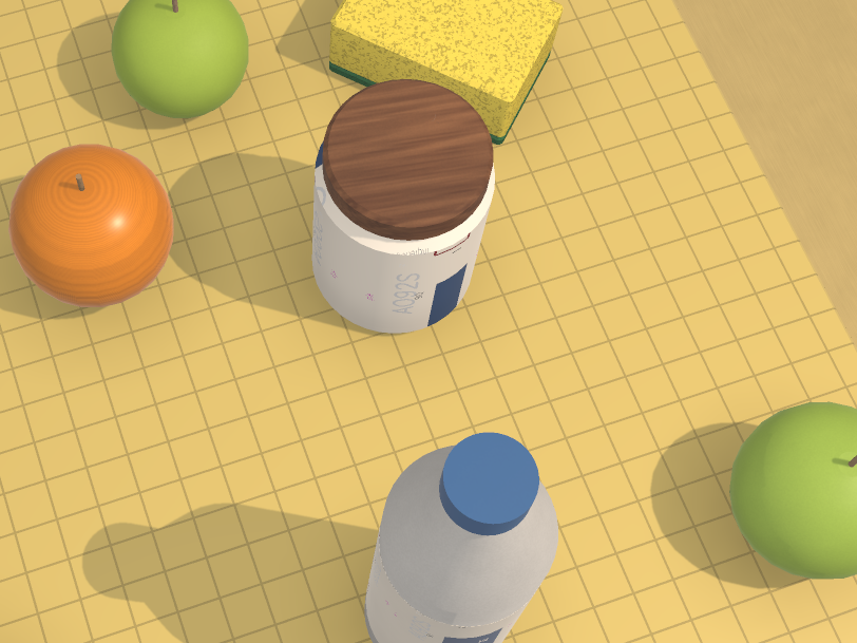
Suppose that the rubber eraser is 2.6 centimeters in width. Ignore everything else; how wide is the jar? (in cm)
Somewhere near 7.2 centimeters.
